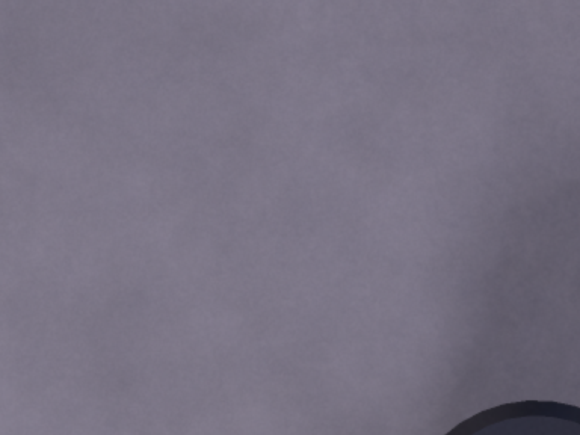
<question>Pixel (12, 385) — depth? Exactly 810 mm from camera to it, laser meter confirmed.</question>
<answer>810 mm</answer>
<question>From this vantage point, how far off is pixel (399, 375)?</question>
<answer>804 mm</answer>
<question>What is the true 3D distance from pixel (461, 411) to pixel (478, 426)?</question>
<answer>117 mm</answer>
